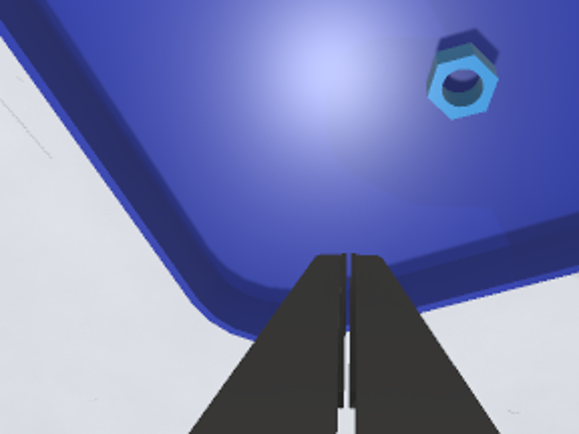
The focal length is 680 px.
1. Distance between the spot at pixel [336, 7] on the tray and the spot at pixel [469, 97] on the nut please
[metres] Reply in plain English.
Somewhere around 0.05 metres.
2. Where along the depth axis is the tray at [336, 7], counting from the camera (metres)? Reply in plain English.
Somewhere near 0.208 metres.
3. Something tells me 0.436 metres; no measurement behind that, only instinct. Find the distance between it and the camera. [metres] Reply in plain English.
The tray at [336, 7] sits about 0.208 metres away.
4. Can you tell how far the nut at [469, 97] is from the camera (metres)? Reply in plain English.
Close to 0.214 metres.
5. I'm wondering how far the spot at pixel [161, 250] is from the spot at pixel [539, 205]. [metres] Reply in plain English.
Just about 0.136 metres.
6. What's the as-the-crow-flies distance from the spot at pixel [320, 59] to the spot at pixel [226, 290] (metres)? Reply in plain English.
~0.104 metres
